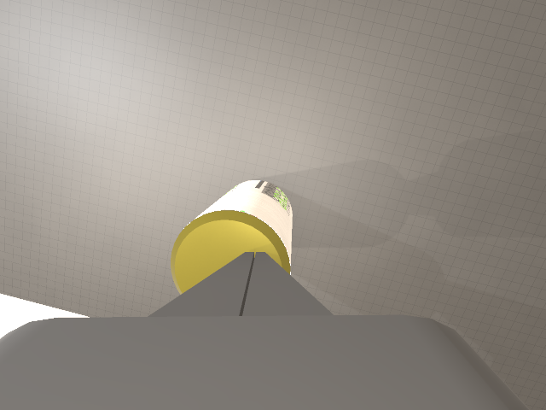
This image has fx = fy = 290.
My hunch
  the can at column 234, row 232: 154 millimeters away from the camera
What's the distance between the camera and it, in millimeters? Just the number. 149
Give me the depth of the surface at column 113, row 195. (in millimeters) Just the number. 279
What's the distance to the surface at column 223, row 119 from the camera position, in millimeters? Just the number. 256
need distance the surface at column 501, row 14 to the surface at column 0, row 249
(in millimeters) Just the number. 503
